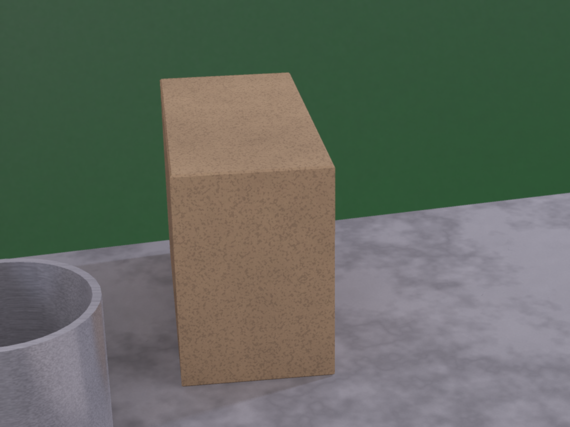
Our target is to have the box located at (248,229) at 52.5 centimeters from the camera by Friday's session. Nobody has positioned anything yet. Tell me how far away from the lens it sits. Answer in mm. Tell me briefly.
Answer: The depth at the box located at (248,229) is 449 millimeters.
